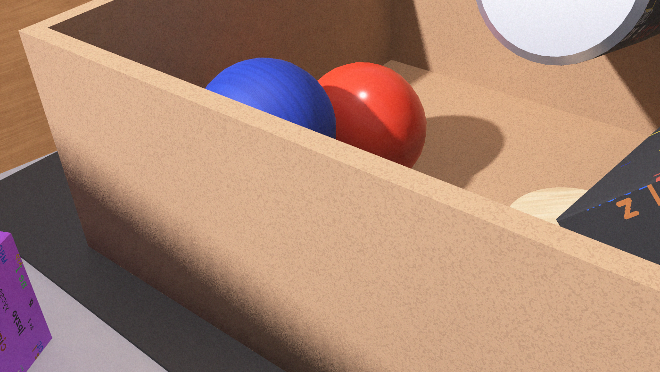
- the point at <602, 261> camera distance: 18.9 cm
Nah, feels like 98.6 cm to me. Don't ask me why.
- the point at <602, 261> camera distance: 18.9 cm
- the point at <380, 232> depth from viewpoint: 23.7 cm
